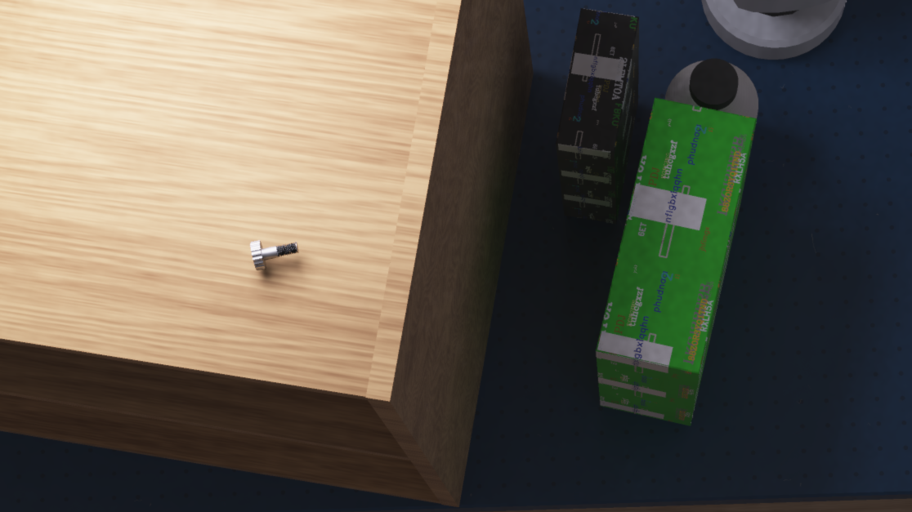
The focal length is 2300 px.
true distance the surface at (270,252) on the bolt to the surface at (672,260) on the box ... 33.1 cm.
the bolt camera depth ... 112.6 cm.
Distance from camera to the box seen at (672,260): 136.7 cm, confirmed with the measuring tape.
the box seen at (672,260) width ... 6.3 cm.
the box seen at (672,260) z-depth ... 136.7 cm.
